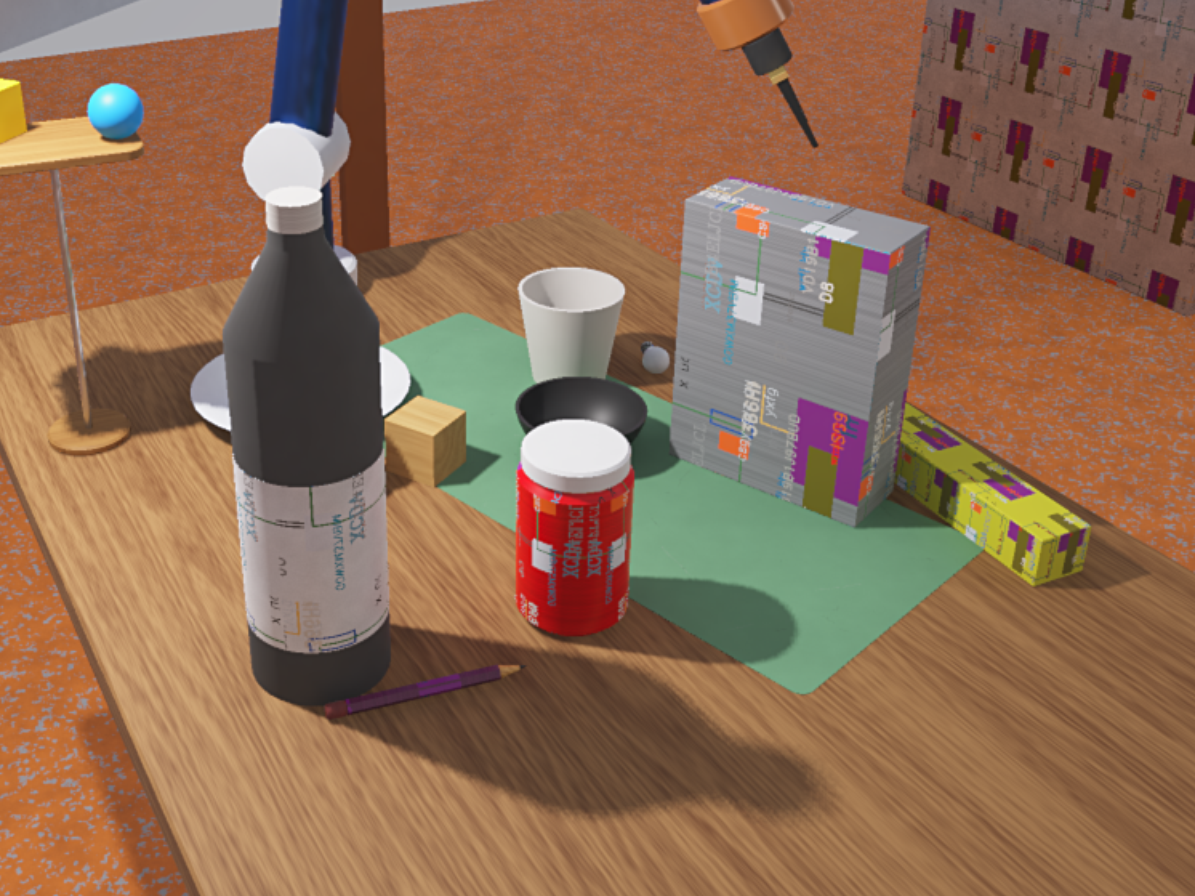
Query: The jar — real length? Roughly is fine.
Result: About 14 cm.
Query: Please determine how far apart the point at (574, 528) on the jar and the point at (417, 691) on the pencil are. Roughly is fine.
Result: About 14 cm.
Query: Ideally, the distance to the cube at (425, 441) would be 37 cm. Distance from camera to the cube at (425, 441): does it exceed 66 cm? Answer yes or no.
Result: Yes.
